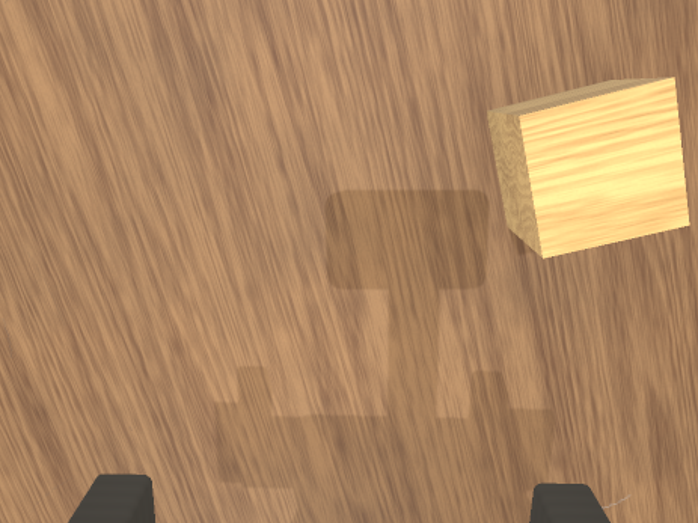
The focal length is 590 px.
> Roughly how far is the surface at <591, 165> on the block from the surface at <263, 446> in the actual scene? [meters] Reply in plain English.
I get 0.14 m.
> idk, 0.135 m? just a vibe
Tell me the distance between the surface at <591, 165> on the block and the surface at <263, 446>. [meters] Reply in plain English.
I'd say 0.14 m.
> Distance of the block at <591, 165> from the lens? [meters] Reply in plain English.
The depth is 0.145 m.
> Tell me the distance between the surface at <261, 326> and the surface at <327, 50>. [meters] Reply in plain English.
Just about 0.089 m.
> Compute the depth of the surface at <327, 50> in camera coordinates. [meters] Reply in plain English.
0.172 m from the camera.
